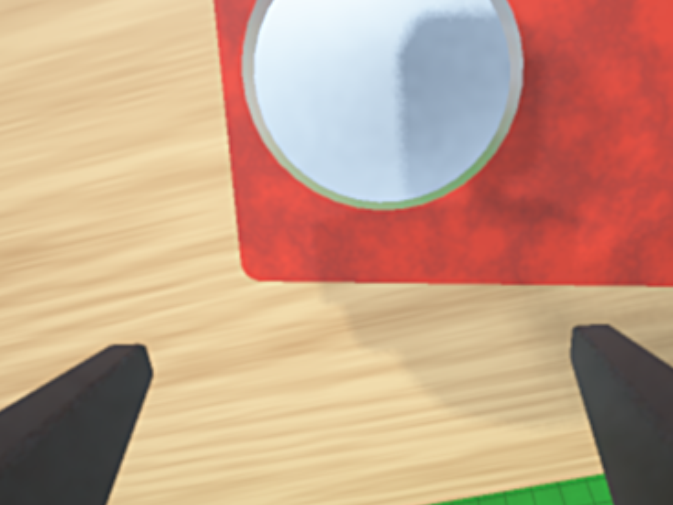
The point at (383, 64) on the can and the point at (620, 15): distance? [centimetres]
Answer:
~14.8 centimetres
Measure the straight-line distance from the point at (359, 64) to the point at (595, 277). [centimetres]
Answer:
~19.8 centimetres
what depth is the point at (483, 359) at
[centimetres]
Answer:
~32.1 centimetres
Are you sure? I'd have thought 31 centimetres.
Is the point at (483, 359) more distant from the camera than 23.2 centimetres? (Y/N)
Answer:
Y
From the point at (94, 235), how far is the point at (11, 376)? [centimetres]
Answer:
~10.6 centimetres
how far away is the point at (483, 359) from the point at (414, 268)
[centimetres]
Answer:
~6.9 centimetres
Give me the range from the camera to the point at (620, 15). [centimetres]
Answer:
~23.9 centimetres
